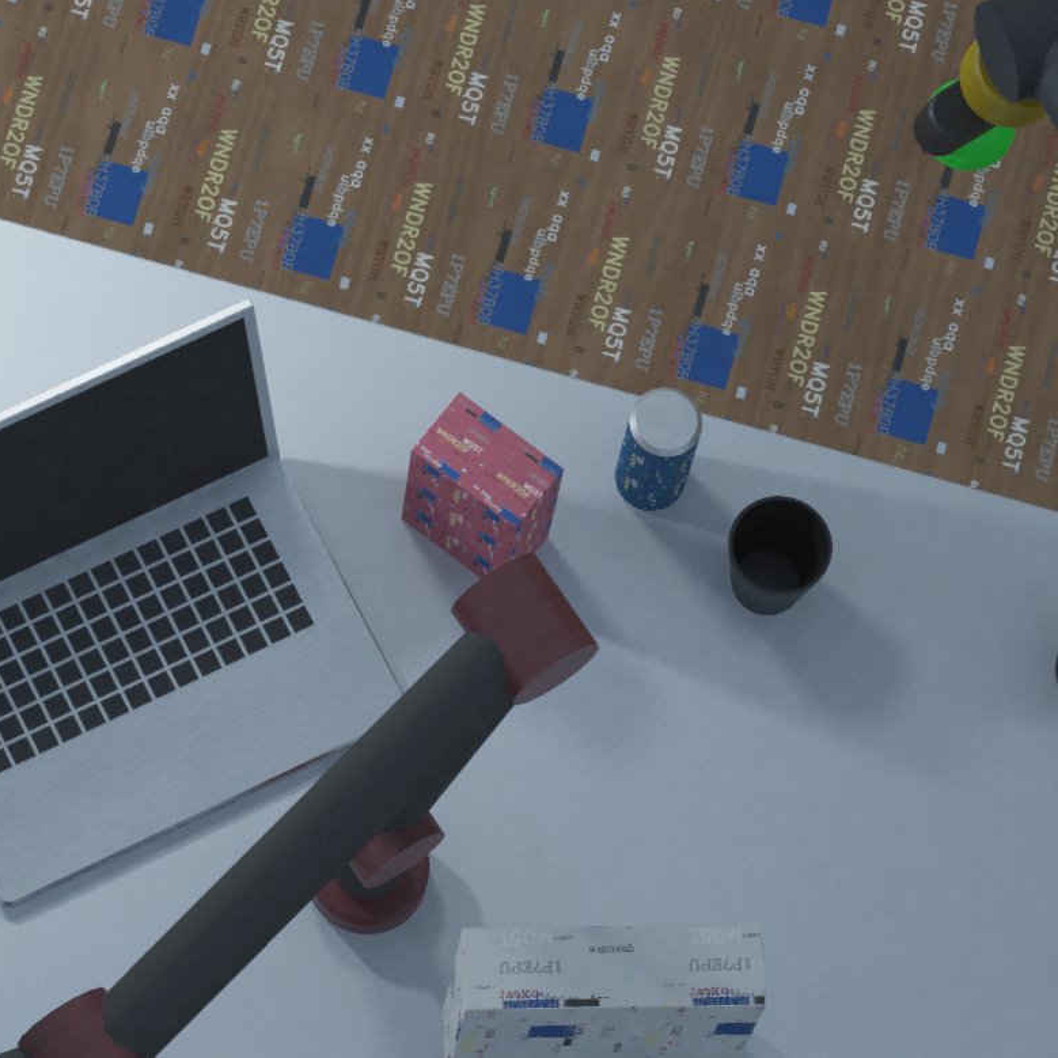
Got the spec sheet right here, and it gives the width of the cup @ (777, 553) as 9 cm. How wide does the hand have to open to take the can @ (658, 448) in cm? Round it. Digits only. 5
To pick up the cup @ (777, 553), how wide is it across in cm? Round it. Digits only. 9
